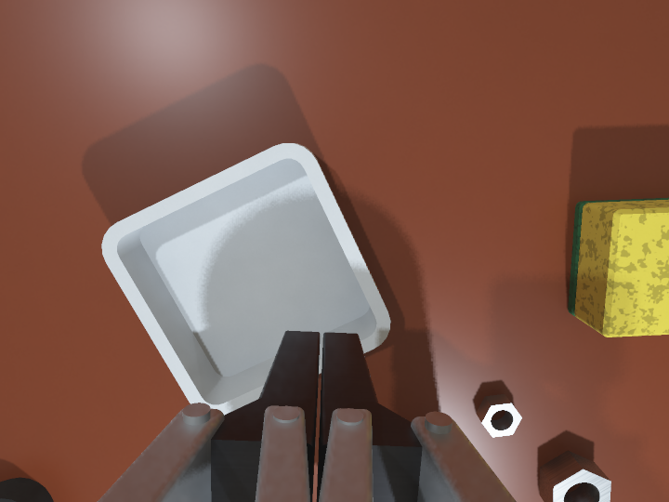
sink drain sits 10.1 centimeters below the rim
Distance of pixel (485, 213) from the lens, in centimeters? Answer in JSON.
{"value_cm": 25}
